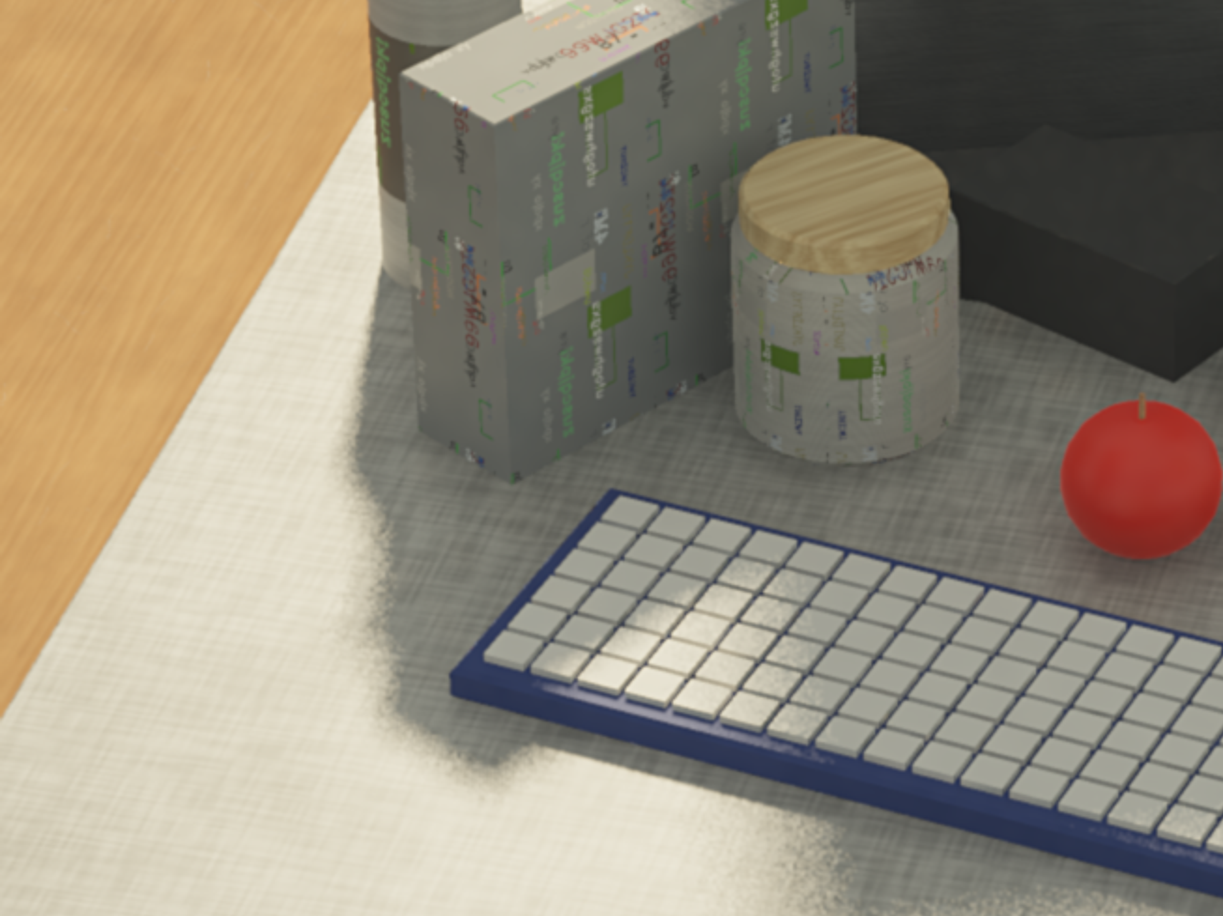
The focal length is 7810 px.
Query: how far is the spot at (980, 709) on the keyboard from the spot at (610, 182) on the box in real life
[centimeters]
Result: 27 cm.
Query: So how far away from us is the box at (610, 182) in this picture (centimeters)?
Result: 293 cm.
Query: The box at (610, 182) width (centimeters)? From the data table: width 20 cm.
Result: 20 cm.
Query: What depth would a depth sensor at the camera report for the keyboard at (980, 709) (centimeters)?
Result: 288 cm.
